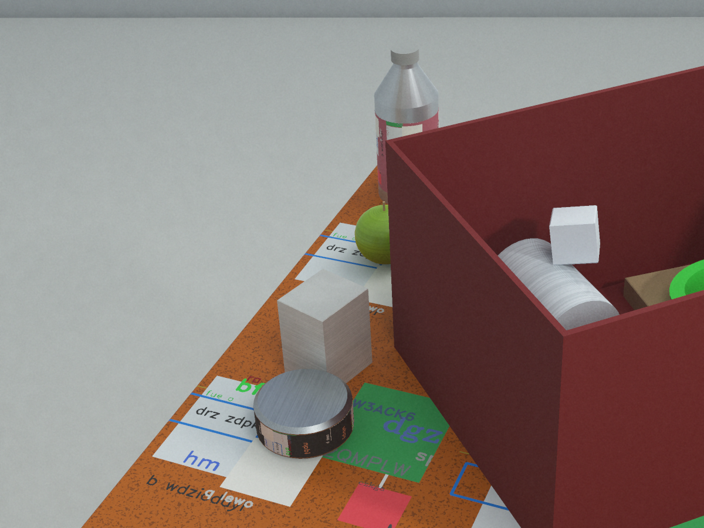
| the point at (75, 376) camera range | 245.8 cm |
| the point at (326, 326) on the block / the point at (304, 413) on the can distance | 8 cm |
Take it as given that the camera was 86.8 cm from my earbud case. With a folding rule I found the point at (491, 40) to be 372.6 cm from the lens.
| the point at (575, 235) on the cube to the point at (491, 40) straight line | 277.7 cm |
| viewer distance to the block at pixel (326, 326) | 104.7 cm |
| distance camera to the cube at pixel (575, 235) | 104 cm |
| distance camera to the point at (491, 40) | 372.6 cm |
